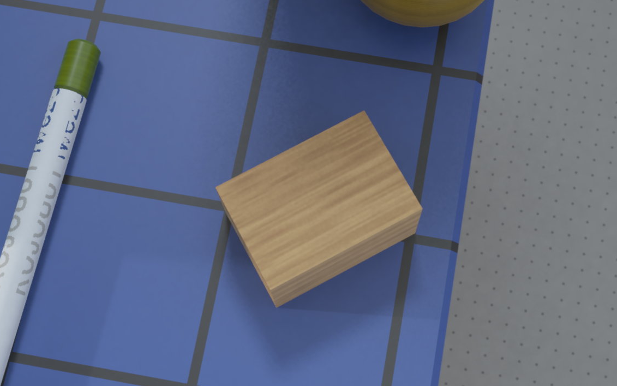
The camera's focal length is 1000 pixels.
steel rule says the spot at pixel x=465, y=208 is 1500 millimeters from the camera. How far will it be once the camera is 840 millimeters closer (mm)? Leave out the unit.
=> 660
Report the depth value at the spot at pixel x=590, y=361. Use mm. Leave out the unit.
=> 1431
